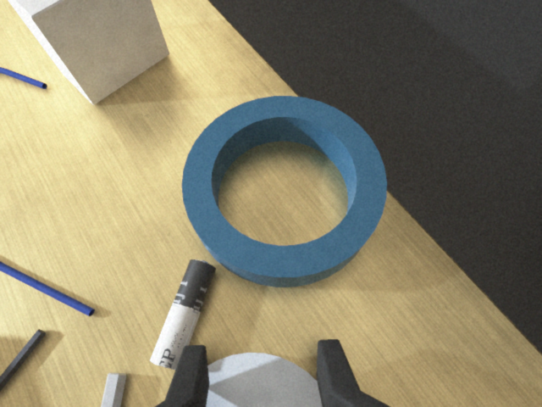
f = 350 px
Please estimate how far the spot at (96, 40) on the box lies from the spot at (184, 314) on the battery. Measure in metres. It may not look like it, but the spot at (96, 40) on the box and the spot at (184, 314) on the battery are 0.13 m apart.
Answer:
0.13 m
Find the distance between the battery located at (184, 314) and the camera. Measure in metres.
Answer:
0.129 m
